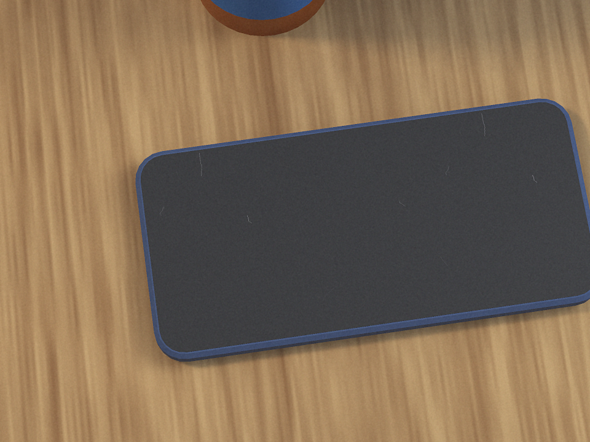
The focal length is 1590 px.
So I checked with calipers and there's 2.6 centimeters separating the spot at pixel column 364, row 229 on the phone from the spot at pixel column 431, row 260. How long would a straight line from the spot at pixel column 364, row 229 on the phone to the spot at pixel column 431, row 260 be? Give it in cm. 2.6 centimeters
